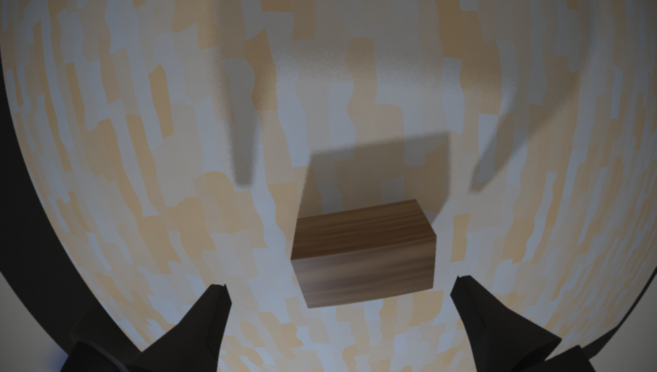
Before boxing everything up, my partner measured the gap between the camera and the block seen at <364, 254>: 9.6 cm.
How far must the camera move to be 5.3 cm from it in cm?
Going by the figure you gave, it's 4.3 cm.
